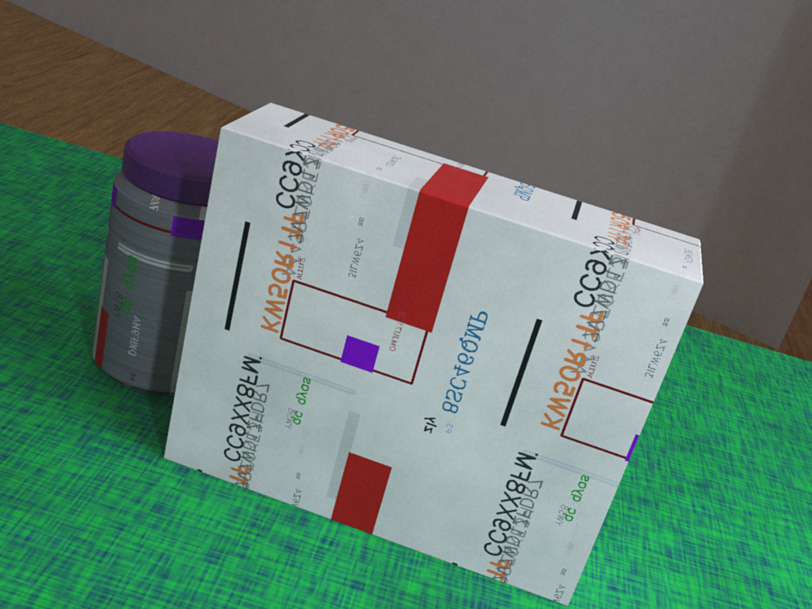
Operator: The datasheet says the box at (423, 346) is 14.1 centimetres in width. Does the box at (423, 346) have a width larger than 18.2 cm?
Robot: No
